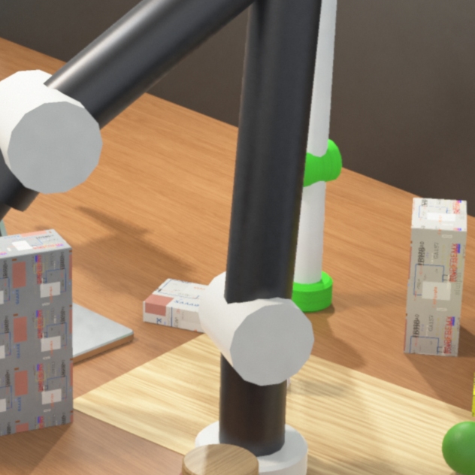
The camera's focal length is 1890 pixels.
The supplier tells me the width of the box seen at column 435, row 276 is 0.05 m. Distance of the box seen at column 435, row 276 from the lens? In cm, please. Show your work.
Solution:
Real size ≈ 5.0 cm (your figure)
Endpoints: (408, 275), (462, 279)
Size in pixels = √((462 - 408)² + (279 - 275)²) = 54 px
Depth = focal length · real size / size in pixels = 1890 · 5.0 / 54 = 175.0 cm
